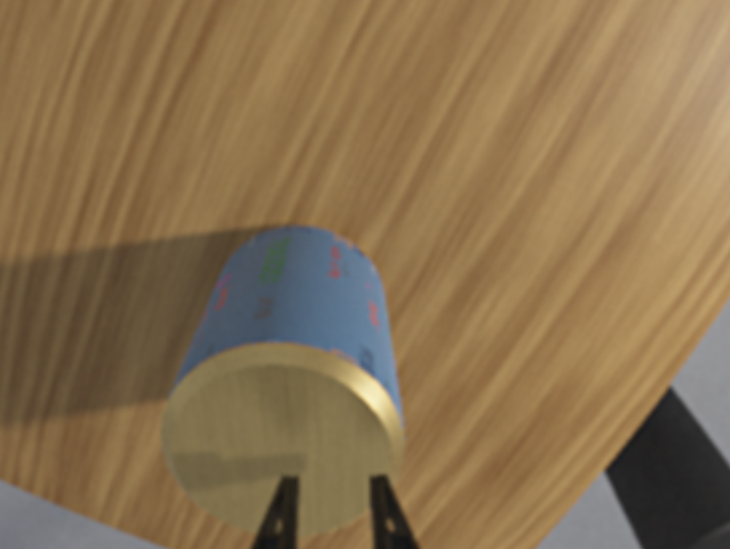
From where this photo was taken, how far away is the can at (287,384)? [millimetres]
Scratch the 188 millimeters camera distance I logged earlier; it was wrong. 168 millimeters.
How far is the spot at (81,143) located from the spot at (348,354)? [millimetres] 158 millimeters.
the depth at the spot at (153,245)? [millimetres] 267 millimeters.
